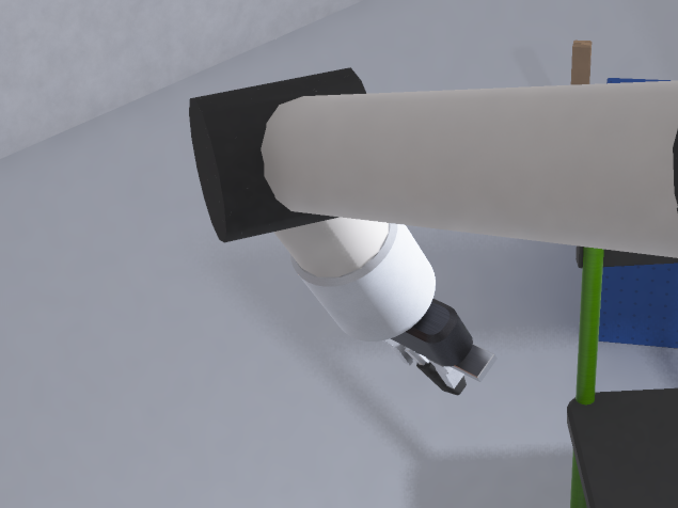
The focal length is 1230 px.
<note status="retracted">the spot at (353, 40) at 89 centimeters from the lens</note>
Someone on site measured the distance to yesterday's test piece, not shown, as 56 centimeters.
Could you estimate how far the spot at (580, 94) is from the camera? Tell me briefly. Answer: It's about 40 centimeters away.
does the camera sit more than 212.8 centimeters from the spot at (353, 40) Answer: yes
